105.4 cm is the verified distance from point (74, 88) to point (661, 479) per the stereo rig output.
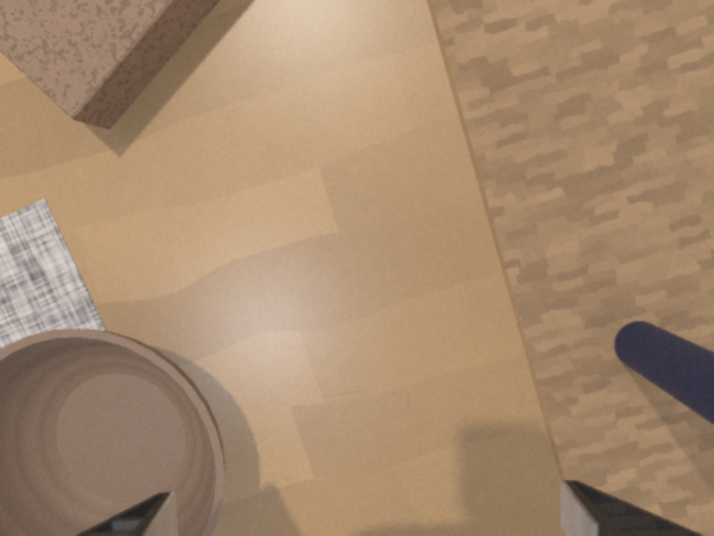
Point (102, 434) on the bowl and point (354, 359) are 9 cm apart.
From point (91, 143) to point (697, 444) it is 103.9 cm.
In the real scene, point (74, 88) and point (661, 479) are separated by 105.4 cm, point to point.
